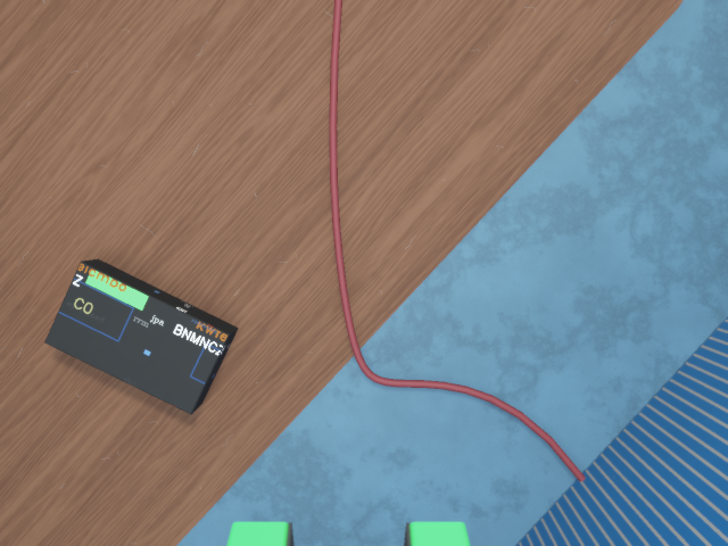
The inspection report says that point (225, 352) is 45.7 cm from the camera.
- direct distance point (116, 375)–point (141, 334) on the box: 3.6 cm
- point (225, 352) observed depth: 45.7 cm
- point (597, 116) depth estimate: 44.2 cm
